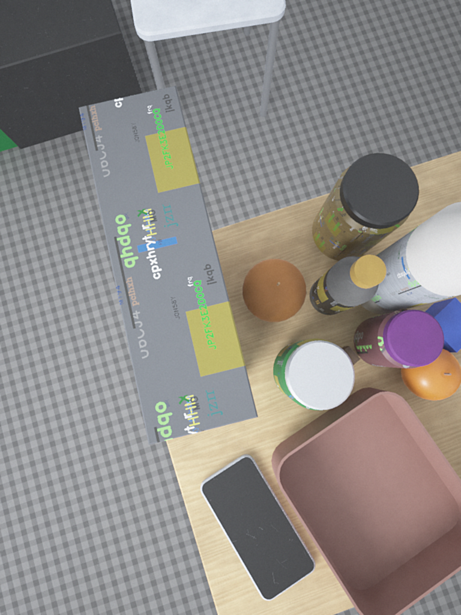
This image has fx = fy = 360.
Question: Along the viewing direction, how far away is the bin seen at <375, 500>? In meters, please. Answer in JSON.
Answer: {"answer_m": 0.451}

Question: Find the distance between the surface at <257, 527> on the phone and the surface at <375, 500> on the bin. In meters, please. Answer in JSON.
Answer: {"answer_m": 0.149}

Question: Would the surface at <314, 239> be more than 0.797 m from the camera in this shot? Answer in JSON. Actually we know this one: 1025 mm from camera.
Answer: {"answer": true}

